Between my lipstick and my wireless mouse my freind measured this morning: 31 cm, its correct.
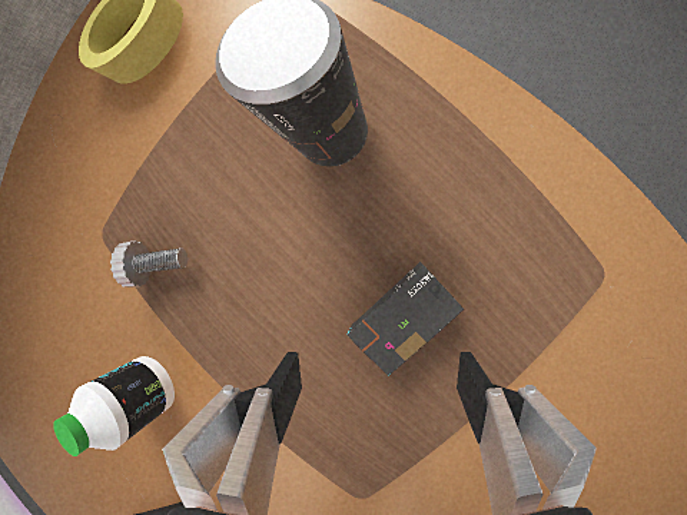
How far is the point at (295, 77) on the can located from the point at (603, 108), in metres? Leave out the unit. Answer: 1.448
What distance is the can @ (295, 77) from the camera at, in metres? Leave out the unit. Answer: 0.112
